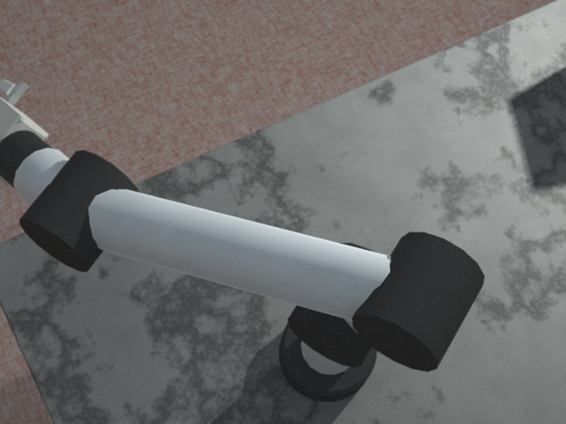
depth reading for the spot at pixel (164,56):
222.1 cm
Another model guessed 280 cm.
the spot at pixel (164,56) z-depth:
222.1 cm
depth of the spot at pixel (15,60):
218.6 cm
